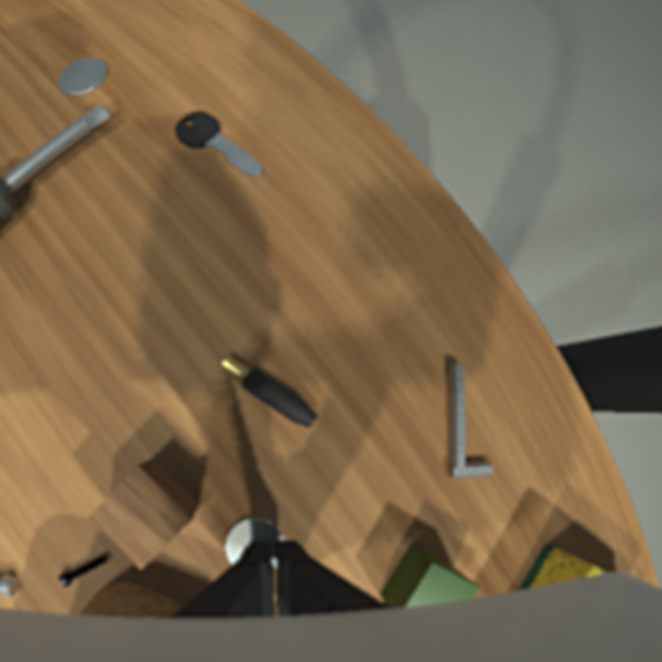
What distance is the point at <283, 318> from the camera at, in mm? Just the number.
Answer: 178
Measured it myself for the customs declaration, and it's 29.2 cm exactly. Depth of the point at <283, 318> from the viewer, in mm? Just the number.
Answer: 292
